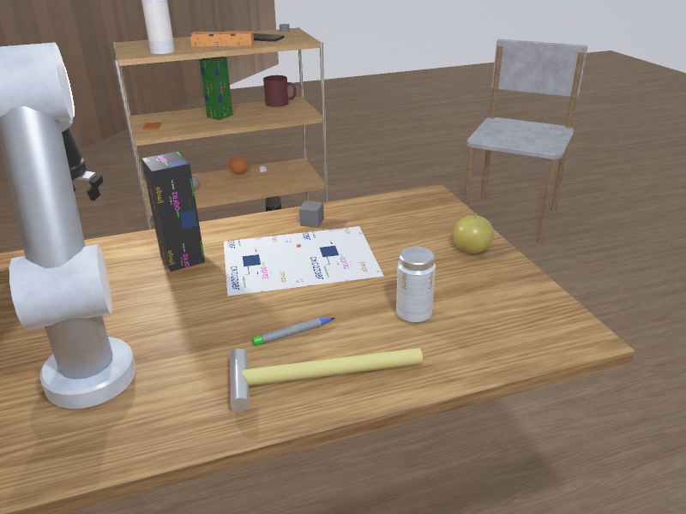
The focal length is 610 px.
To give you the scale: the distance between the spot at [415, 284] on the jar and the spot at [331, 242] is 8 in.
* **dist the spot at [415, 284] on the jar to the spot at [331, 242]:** 8 in
